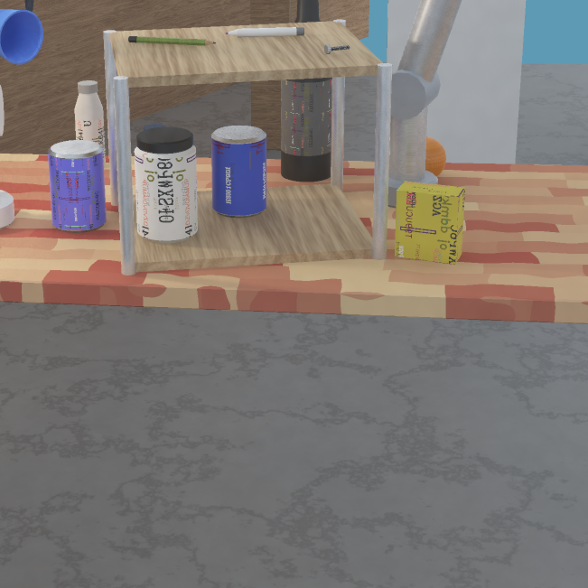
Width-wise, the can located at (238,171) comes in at 0.07 metres.
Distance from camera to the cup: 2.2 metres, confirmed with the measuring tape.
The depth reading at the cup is 2.2 metres.
